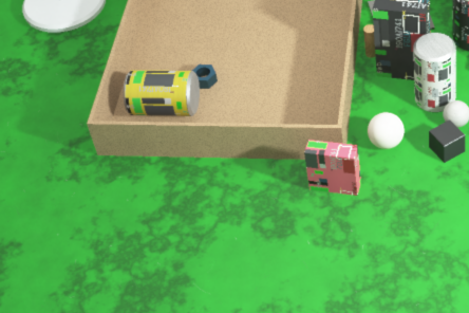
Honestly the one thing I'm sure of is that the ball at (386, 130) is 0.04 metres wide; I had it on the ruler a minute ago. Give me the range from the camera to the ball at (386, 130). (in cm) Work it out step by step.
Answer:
Real size = 4.0 cm (given)
Endpoints: (368, 131), (402, 131)
Apparent size = 402 − 368 = 34 px
Focal length ≈ 1100 px
Depth = focal length × real size ÷ apparent size = 1100 × 4.0 ÷ 34 = 129.4 cm
